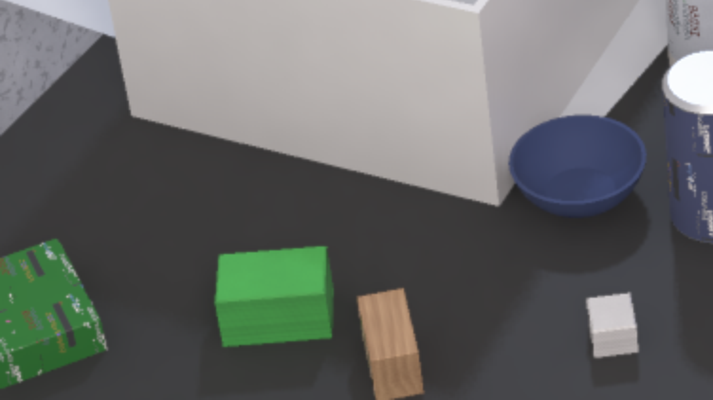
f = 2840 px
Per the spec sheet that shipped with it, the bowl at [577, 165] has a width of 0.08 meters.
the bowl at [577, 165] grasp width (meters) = 0.08
